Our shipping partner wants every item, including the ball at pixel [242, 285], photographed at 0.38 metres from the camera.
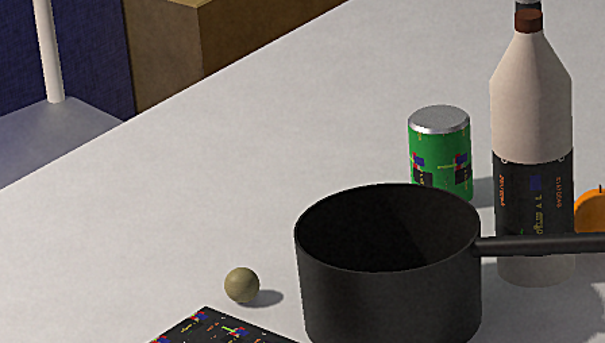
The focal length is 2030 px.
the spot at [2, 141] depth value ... 3.15 metres.
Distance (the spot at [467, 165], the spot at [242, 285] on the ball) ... 0.34 metres.
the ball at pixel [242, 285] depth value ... 2.25 metres.
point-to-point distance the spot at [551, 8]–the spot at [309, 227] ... 0.86 metres.
